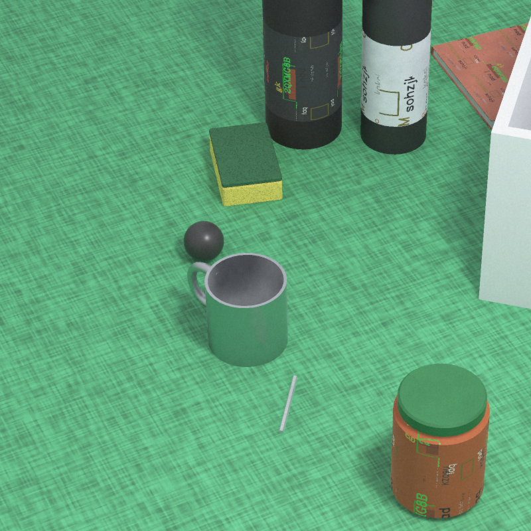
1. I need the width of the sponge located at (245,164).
7 cm.
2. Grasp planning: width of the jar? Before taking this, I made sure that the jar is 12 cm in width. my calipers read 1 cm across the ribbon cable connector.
12 cm.
